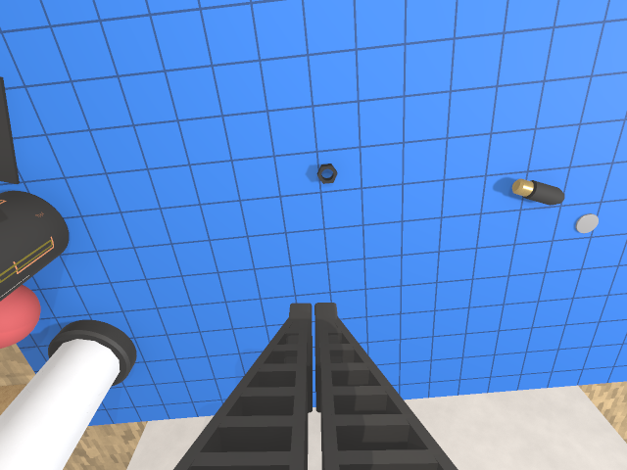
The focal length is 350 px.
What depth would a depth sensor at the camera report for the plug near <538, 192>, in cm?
31.4
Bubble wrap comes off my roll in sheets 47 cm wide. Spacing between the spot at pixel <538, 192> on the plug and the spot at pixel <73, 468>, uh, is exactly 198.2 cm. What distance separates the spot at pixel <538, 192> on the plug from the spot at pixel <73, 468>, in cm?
198.2
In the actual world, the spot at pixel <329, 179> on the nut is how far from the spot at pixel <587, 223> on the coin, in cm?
24.4
